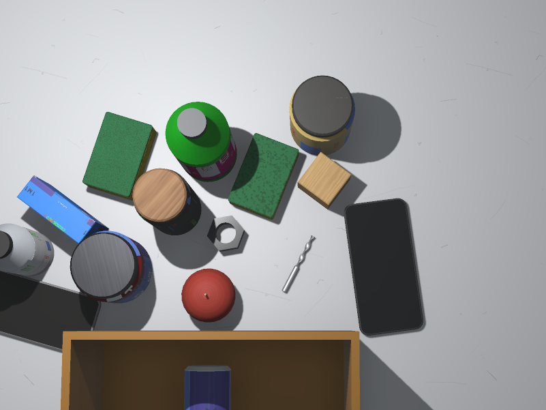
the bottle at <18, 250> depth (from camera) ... 105.3 cm
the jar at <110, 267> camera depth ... 106.3 cm
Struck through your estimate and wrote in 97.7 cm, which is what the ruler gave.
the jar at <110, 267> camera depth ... 97.7 cm
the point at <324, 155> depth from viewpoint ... 103.8 cm
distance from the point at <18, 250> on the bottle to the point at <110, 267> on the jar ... 9.2 cm
